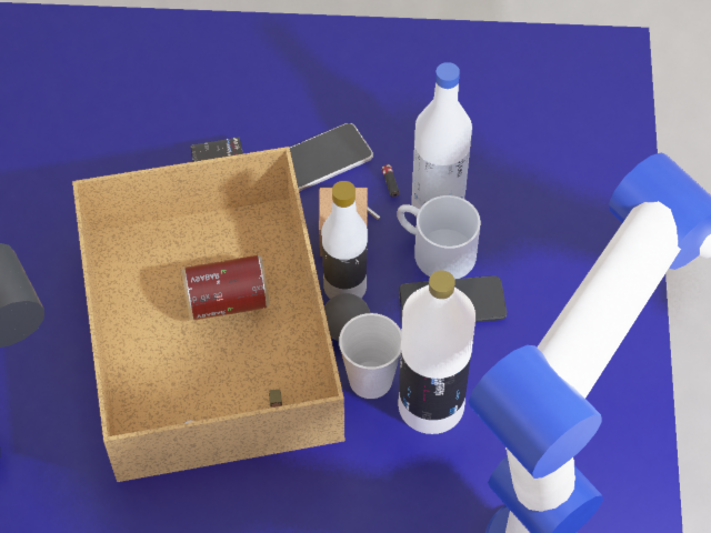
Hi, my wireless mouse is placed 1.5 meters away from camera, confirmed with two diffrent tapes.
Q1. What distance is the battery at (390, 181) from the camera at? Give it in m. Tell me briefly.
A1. Looks like 2.19 meters.

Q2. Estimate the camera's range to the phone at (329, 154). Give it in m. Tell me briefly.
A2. Roughly 2.23 meters from the viewpoint.

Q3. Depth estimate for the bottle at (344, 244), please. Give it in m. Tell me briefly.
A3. 1.98 meters, roughly.

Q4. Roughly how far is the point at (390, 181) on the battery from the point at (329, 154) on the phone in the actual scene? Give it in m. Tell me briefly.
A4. They're about 0.1 meters apart.

